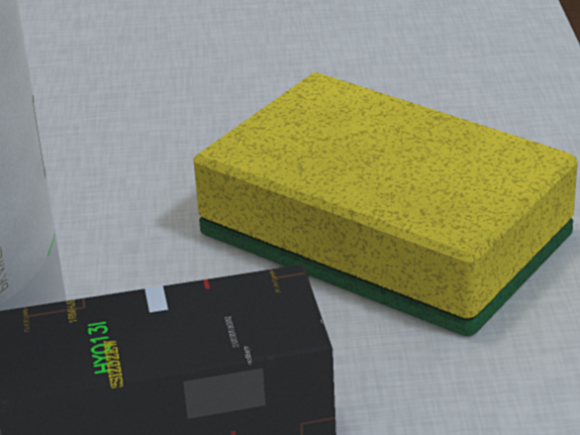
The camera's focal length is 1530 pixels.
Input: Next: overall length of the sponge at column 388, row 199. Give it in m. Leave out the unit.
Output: 0.112
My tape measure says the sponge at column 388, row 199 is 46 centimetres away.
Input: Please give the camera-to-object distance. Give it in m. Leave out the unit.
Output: 0.46
